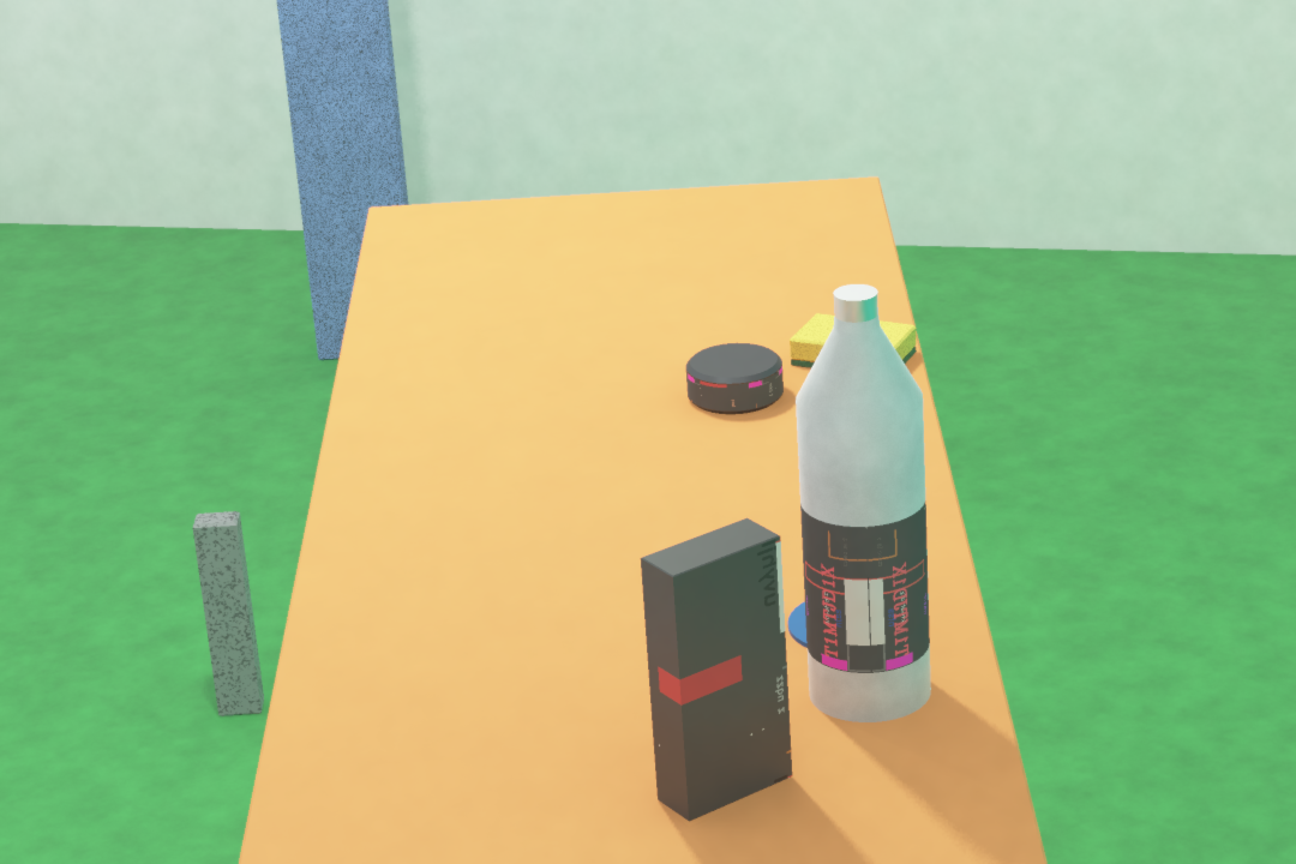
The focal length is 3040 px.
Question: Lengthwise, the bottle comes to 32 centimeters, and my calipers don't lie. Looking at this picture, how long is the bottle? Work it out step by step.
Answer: Physical size ≈ 32.0 cm (your figure)
Answer: 32.0 cm
